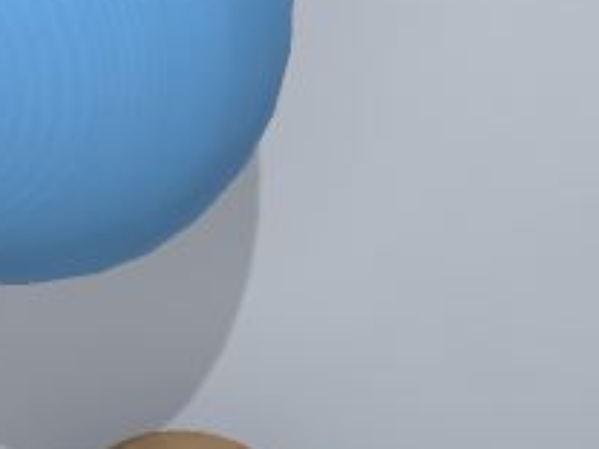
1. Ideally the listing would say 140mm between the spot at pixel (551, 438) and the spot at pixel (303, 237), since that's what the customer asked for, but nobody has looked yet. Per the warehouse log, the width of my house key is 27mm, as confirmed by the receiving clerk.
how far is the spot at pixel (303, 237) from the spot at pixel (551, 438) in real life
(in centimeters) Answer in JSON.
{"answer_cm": 7.3}
